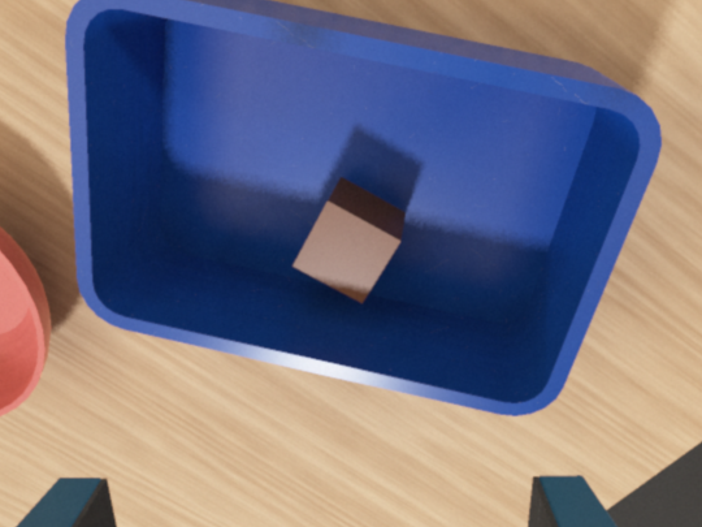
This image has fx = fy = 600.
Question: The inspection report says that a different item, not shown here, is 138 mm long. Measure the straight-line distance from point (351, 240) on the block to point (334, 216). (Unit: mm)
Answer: 11

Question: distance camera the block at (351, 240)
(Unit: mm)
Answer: 224

